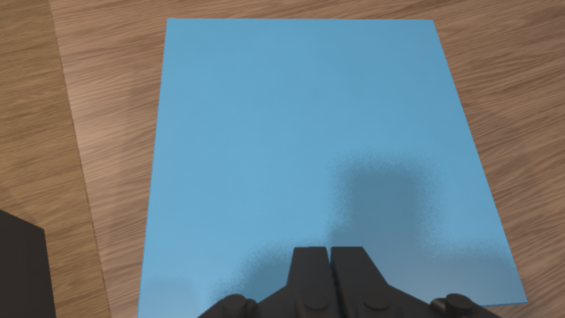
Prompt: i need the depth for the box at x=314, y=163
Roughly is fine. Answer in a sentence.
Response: The camera is separated from the box at x=314, y=163 by 21 cm.

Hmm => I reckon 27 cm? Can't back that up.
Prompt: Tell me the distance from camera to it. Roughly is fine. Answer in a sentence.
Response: Seen from the camera, the box at x=314, y=163 lies at a depth of 21 cm.

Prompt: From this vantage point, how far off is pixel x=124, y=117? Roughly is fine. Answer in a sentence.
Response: Along the camera's viewing axis, pixel x=124, y=117 is 31 cm out.

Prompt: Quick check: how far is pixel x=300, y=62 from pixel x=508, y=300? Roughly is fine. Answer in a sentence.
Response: A string stretched from pixel x=300, y=62 to pixel x=508, y=300 would measure 19 cm.

